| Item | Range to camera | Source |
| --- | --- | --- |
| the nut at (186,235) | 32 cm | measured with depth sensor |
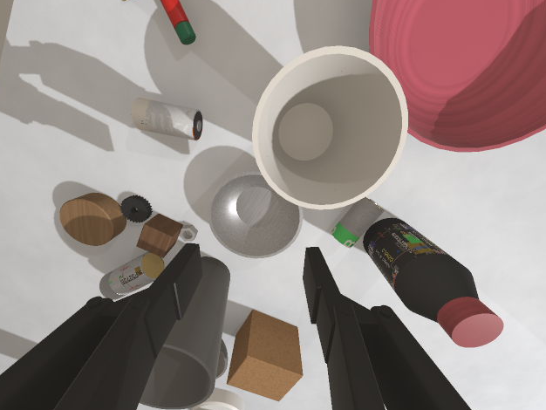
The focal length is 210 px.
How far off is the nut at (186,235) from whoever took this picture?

32 cm.

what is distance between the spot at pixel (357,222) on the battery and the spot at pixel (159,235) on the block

About 26.8 cm.

